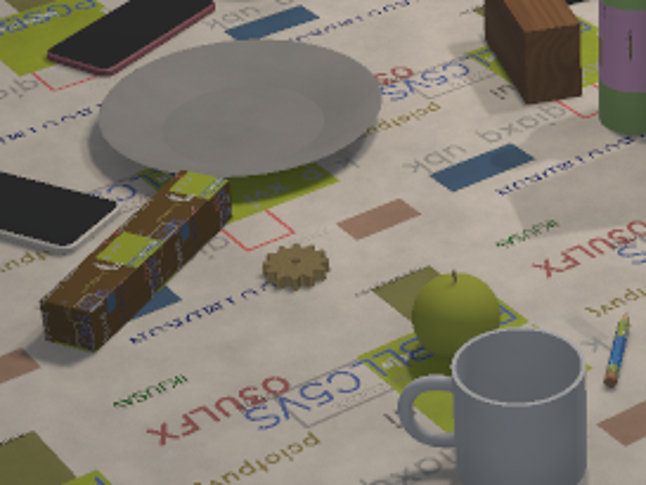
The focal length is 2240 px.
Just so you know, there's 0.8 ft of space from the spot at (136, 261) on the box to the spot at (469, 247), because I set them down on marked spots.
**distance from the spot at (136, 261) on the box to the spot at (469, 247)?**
0.8 ft

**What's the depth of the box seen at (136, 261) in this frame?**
5.2 ft

